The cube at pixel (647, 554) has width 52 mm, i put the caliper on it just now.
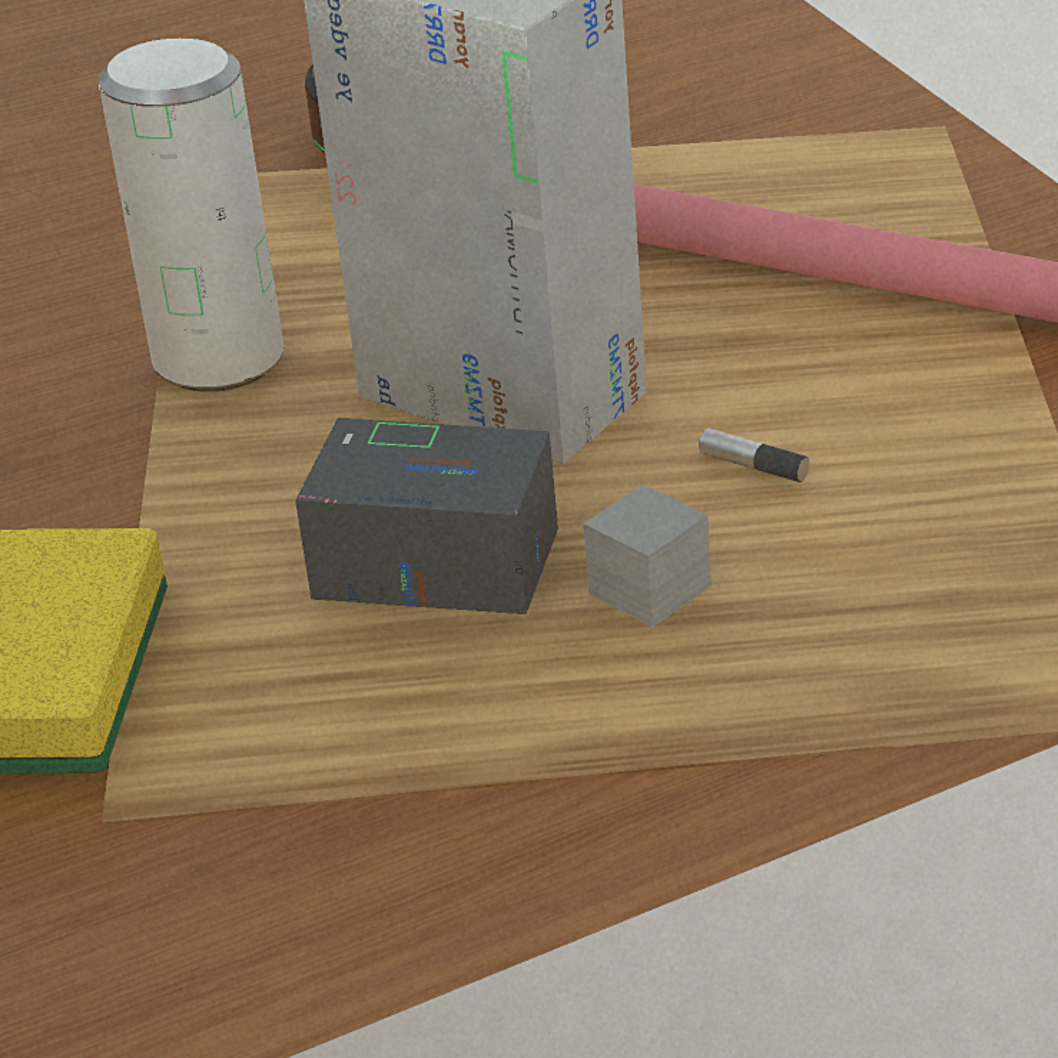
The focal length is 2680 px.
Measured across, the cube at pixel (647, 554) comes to 52 mm.
